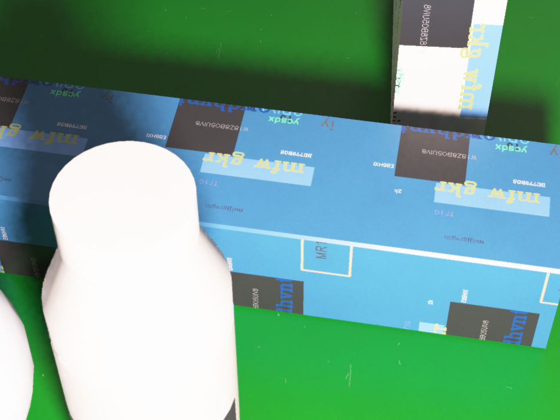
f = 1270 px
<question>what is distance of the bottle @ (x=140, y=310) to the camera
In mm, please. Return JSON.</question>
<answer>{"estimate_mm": 265}</answer>
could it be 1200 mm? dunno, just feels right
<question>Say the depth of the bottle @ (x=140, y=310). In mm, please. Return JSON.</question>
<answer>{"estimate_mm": 265}</answer>
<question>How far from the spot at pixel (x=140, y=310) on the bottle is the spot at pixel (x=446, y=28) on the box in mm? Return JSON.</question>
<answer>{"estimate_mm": 145}</answer>
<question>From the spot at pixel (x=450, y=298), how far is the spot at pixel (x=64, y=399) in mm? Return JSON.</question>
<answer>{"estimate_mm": 110}</answer>
